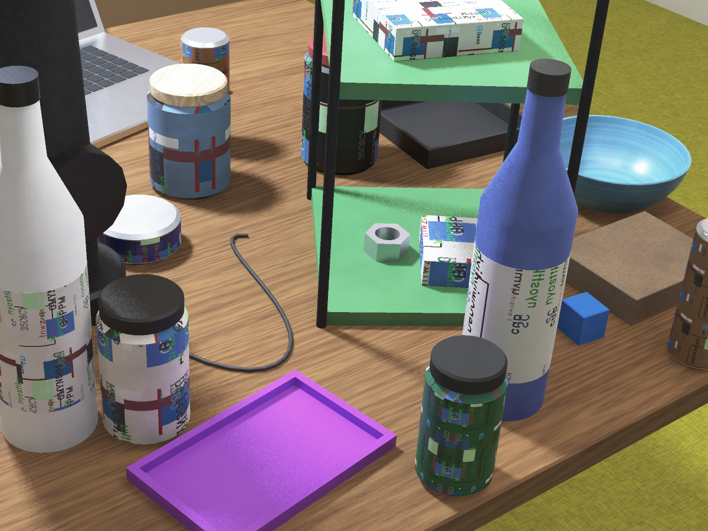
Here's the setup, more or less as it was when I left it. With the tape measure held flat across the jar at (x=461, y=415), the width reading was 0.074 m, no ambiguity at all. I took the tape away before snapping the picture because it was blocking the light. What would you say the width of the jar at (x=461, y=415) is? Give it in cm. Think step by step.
True size = 7.4 cm (your figure)
No estimate is needed, so the answer is 7.4 cm.
